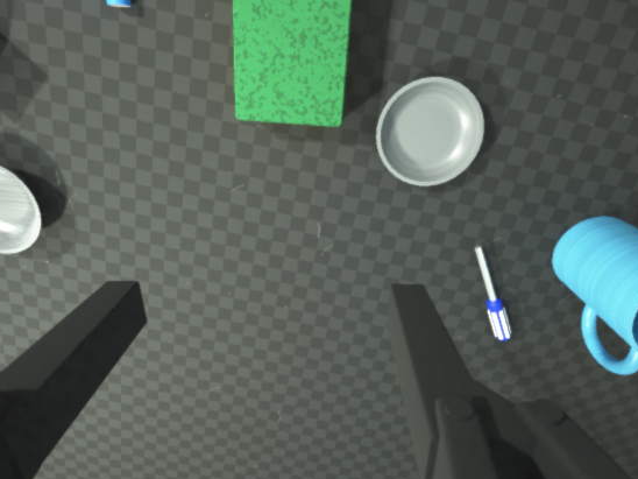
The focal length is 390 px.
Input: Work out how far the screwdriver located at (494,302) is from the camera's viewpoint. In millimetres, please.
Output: About 331 millimetres
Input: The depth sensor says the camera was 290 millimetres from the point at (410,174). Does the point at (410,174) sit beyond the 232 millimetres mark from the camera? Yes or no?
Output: Yes
